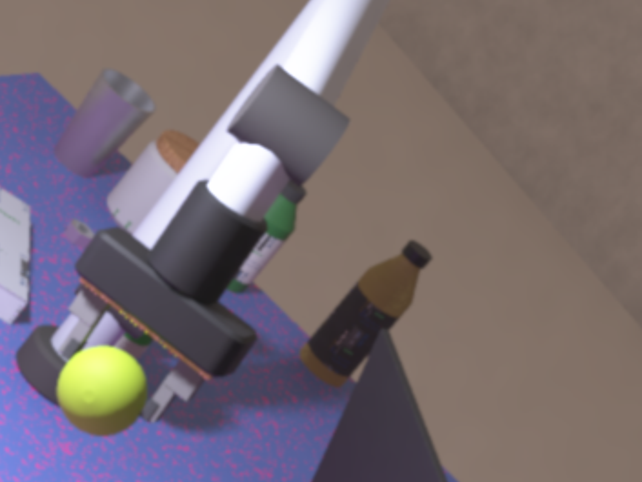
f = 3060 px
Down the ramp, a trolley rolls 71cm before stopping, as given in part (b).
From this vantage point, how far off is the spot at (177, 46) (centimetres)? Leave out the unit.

616

